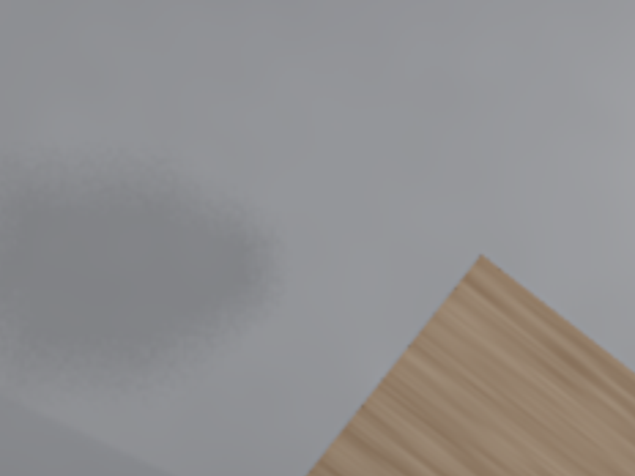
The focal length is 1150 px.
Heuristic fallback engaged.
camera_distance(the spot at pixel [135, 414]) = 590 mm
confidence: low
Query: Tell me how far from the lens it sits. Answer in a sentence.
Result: Relative to the camera, the spot at pixel [135, 414] sits at a depth of 348 mm.
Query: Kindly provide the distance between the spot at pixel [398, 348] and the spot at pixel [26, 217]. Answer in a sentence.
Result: The direct distance between the spot at pixel [398, 348] and the spot at pixel [26, 217] works out to 115 mm.
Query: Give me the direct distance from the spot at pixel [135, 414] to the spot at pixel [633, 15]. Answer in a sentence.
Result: The spot at pixel [135, 414] and the spot at pixel [633, 15] are 186 mm apart.
